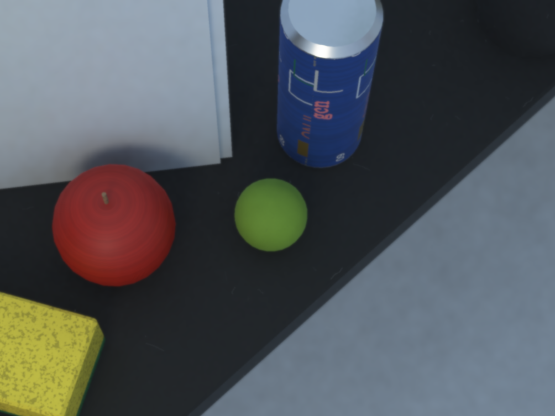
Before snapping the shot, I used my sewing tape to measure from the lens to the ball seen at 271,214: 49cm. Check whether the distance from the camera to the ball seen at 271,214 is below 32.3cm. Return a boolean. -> false
